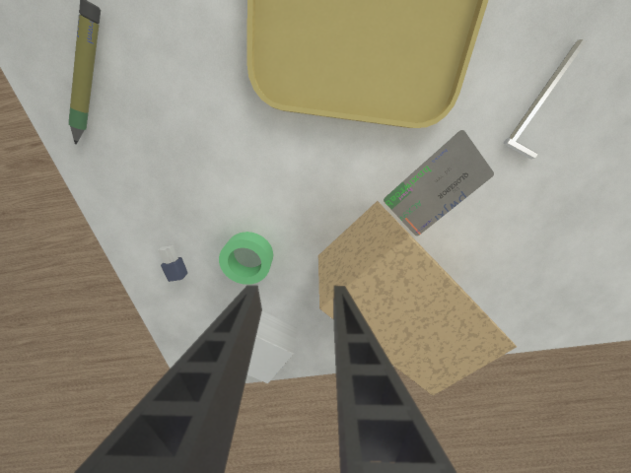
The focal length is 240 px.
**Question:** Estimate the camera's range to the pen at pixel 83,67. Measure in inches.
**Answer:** 7 inches

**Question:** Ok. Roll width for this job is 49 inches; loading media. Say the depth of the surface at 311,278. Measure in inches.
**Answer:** 10 inches

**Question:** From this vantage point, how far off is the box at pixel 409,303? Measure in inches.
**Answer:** 7 inches

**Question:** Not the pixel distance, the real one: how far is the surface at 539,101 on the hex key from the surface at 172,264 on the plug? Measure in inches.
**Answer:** 14 inches

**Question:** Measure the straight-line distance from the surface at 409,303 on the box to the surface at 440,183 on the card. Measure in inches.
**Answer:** 5 inches

